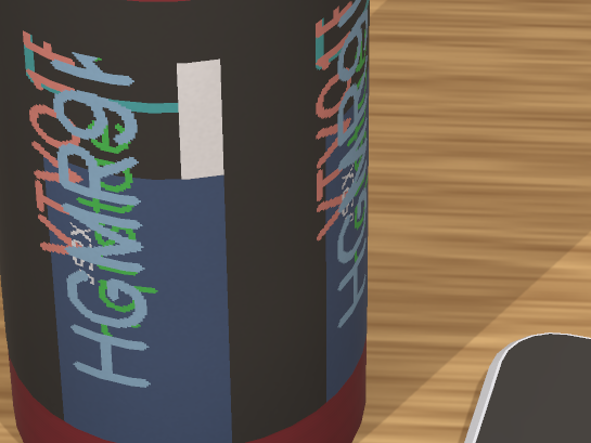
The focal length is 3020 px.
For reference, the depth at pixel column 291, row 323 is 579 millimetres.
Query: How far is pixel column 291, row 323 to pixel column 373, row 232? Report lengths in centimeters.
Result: 9.5
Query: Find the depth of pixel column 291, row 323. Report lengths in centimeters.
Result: 57.9
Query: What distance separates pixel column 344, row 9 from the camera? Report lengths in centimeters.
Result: 54.5
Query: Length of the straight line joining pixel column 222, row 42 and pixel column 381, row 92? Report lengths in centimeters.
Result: 18.4
